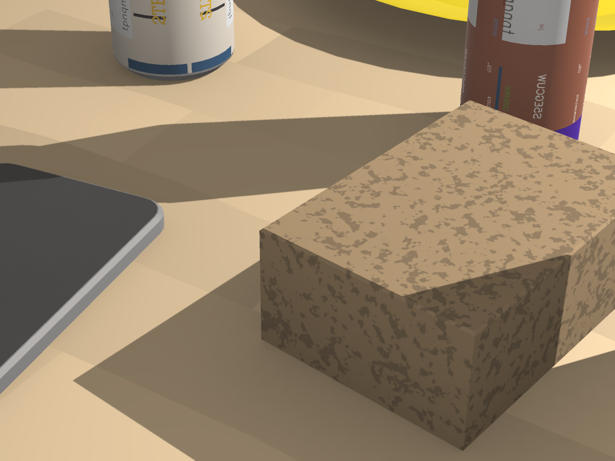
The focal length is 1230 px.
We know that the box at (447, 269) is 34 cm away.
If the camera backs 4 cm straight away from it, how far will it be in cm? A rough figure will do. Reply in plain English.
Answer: That comes to 38 cm.
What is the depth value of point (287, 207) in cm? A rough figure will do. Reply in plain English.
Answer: Depth: 44 cm.
